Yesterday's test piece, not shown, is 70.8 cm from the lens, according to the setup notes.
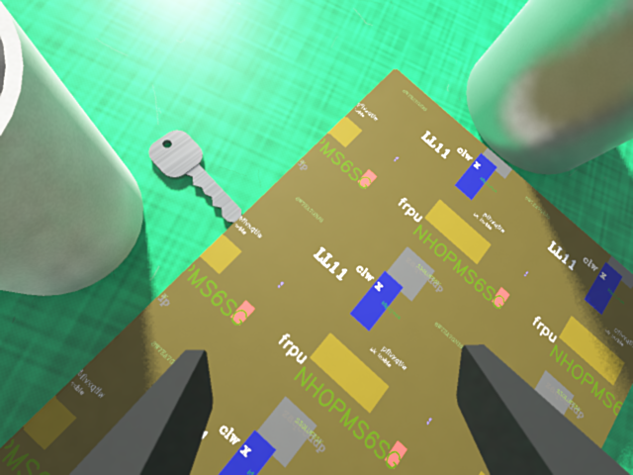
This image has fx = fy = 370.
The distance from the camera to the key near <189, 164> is 16.1 cm.
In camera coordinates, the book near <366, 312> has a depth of 14.5 cm.
